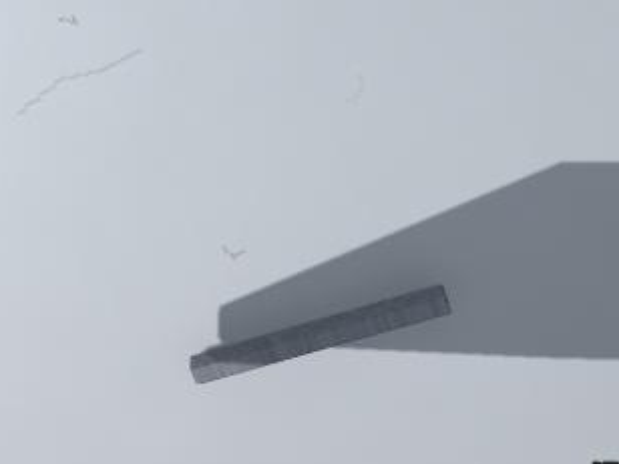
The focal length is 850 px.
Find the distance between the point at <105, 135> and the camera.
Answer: 162 mm
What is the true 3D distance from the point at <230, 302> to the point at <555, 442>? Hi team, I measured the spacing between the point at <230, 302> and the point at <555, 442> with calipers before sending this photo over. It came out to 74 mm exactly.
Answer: 74 mm
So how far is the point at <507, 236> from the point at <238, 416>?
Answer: 68 mm
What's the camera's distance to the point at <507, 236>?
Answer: 166 mm
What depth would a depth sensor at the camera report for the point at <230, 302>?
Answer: 173 mm
